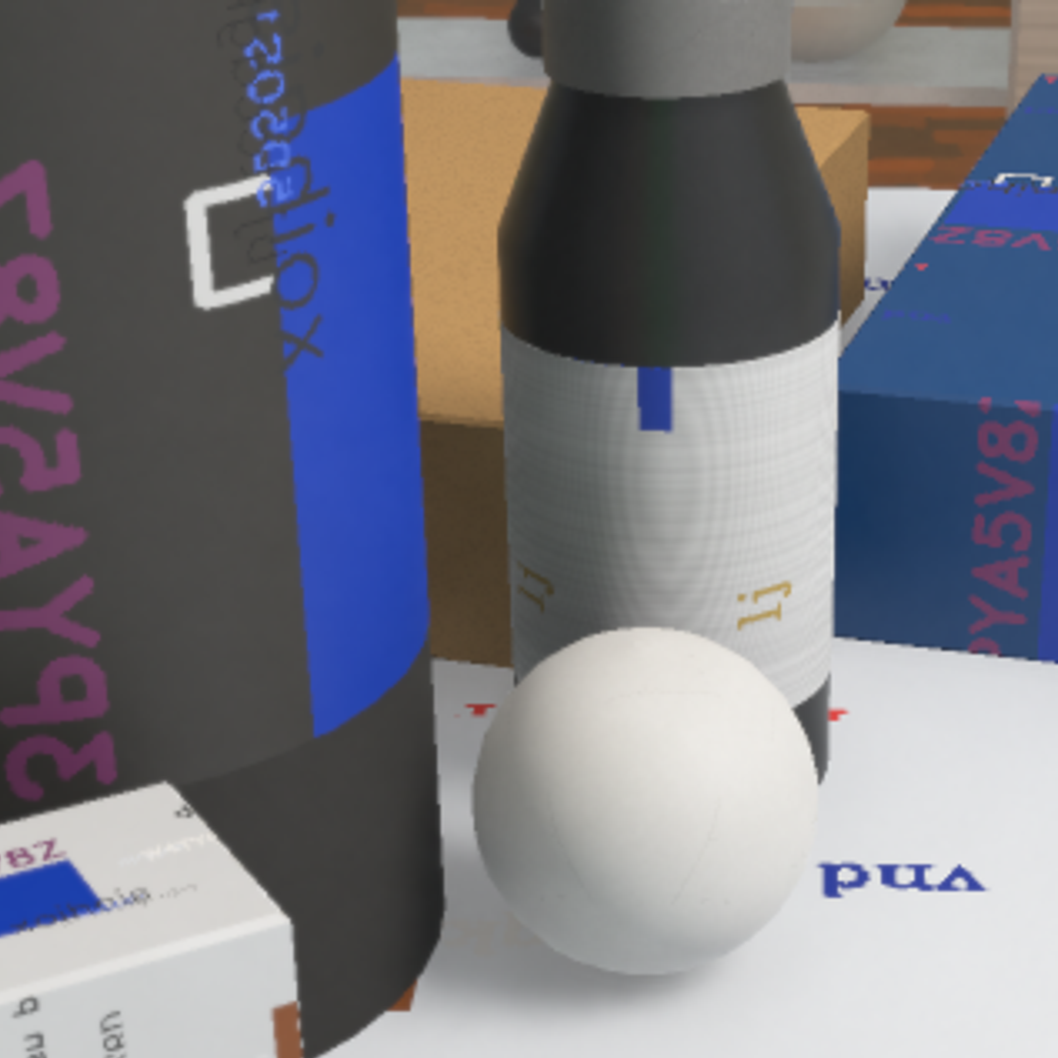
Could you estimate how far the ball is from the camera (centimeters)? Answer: 30.4cm
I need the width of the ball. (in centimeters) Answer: 3.9cm
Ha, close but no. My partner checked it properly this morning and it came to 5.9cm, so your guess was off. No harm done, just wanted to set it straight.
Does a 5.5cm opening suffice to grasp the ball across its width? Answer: no
